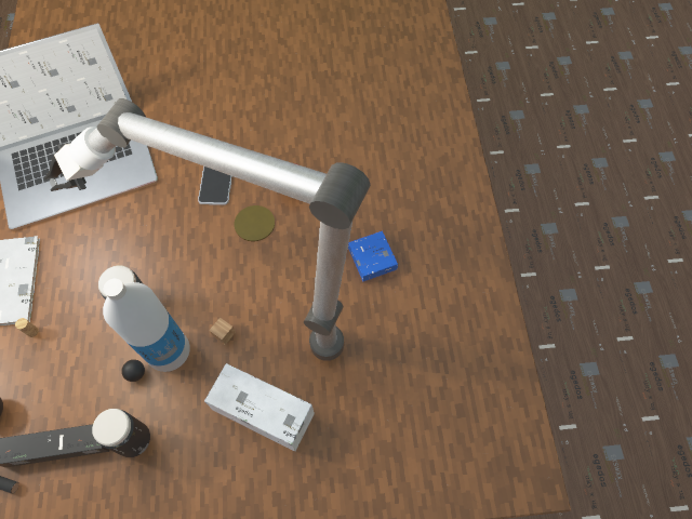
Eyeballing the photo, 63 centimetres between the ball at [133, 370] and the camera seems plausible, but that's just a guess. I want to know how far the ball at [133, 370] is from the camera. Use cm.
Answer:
116 centimetres
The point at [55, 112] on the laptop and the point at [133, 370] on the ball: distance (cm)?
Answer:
67 centimetres
